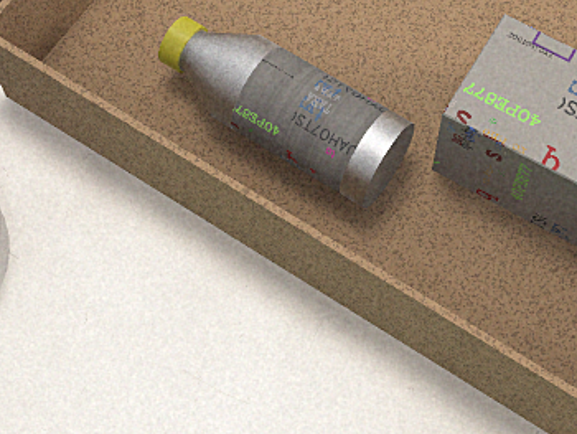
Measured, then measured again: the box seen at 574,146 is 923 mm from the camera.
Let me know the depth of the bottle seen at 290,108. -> Relative to the camera, the bottle seen at 290,108 sits at a depth of 970 mm.
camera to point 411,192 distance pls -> Point 411,192 is at a depth of 1020 mm.
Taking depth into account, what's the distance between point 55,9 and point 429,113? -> From point 55,9 to point 429,113 it is 312 mm.
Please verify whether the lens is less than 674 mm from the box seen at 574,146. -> Nope.
